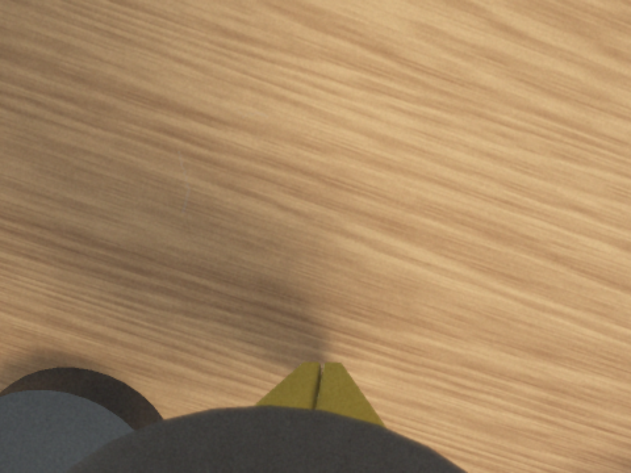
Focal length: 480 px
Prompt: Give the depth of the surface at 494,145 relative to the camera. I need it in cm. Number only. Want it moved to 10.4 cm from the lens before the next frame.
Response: 11.7

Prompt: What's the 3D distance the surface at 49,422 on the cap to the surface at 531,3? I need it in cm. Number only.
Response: 16.4

